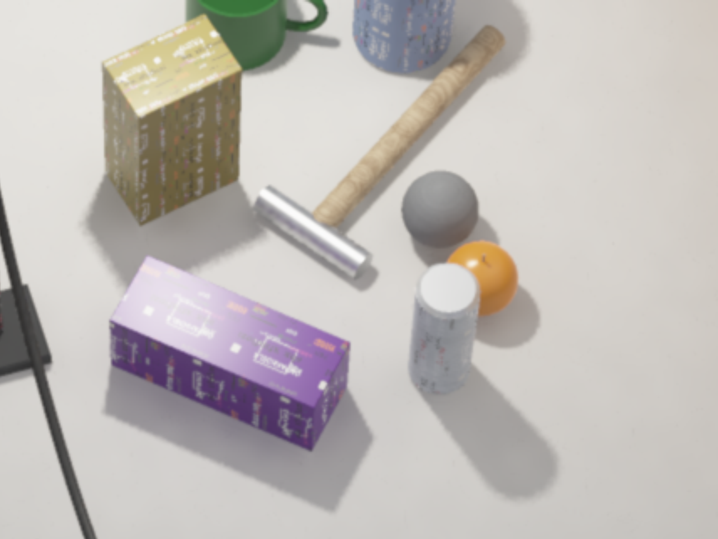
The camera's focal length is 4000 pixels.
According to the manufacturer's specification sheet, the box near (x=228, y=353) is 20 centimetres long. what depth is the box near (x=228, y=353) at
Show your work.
Physical span = 20.0 cm, as given
Opposite edges: (119, 306), (339, 400)
Span in pixels = sqrt((339 - 119)^2 + (400 - 306)^2) = 239 px
Distance from the camera = focal length * physical span / span in pixels = 4000 * 20.0 / 239 = 334.7 cm
